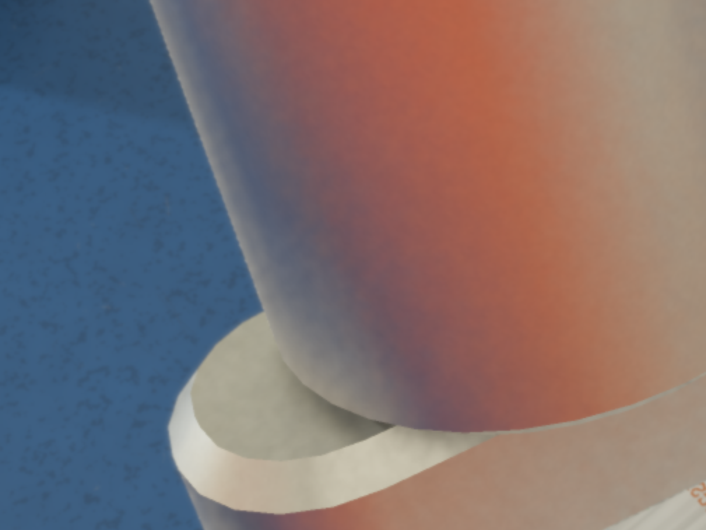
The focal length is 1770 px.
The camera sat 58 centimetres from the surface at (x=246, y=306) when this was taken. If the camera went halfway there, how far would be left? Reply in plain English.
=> That would be 29 centimetres.
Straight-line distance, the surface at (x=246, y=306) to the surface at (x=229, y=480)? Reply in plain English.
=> It comes to 37.2 centimetres.
